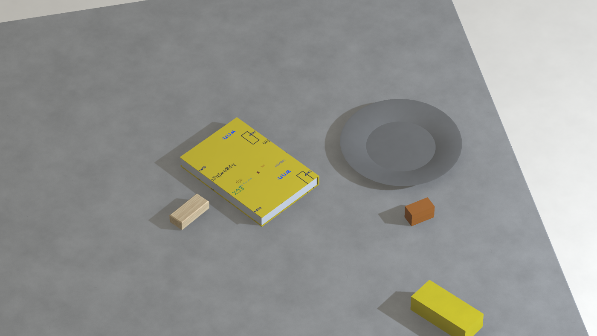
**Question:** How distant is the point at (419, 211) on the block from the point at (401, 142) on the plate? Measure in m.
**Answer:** ~0.18 metres.

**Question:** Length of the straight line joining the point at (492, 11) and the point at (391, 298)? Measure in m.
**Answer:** ~1.62 metres.

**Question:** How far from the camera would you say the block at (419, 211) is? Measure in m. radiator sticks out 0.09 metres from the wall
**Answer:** ~3.78 metres.

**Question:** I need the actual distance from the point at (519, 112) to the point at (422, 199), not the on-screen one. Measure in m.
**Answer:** ~1.2 metres.

